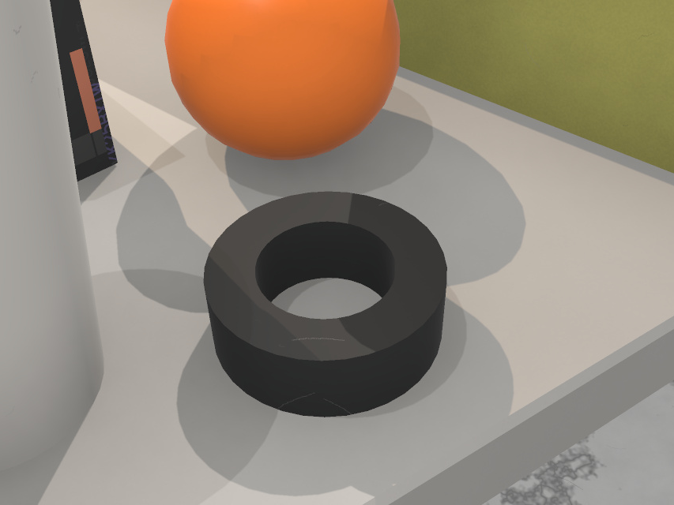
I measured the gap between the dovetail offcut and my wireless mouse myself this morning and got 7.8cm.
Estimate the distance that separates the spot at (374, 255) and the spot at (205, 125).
Roughly 6.5cm
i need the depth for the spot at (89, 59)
Roughly 23.4cm
